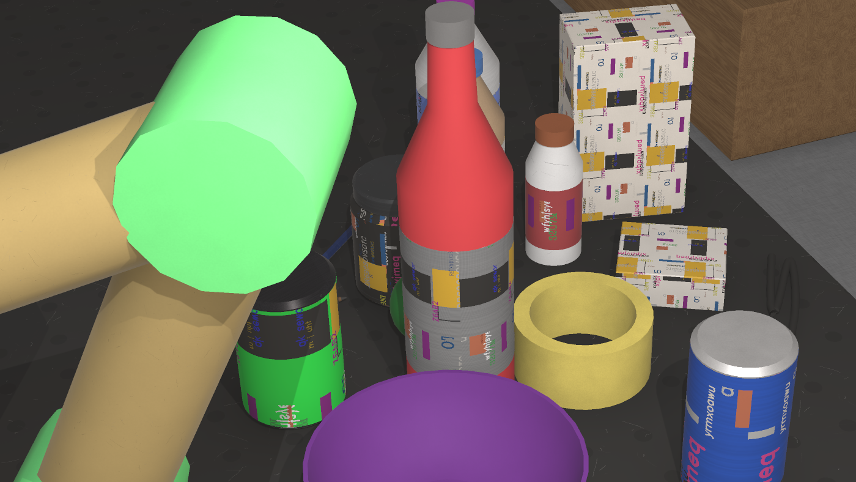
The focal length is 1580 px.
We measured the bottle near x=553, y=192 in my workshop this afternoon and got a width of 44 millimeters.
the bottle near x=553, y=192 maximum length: 124 millimeters.
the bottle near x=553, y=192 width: 44 millimeters.
